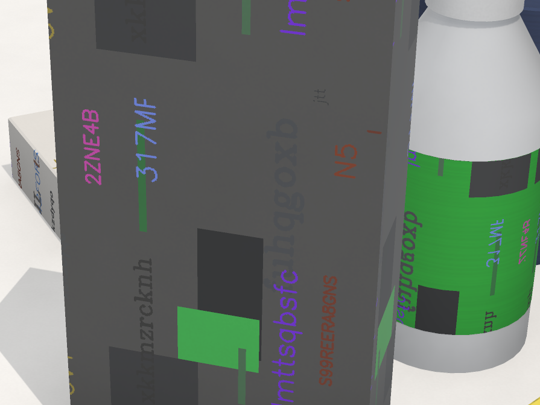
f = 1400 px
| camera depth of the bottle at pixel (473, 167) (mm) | 420 |
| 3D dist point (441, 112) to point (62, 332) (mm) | 152 |
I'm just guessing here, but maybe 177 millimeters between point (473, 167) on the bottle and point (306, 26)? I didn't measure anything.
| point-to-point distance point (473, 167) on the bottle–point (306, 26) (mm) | 103 |
